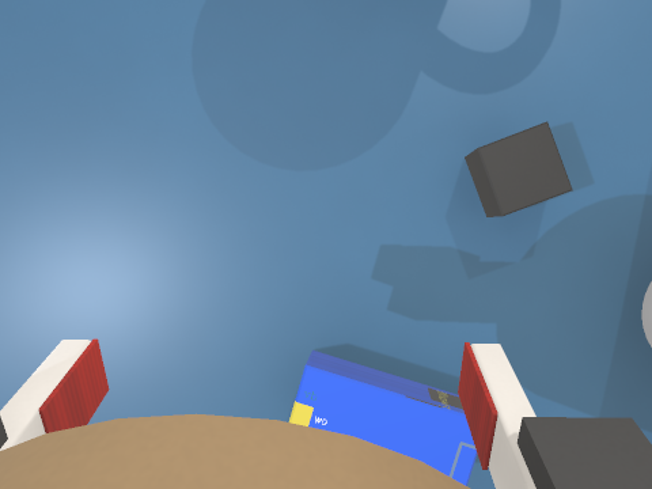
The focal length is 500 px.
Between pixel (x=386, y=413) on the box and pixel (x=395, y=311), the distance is 1.5 in.
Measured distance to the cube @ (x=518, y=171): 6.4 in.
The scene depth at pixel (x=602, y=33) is 7.1 in.
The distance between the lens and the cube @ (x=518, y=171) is 6.4 in.
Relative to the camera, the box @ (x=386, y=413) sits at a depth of 6.8 in.
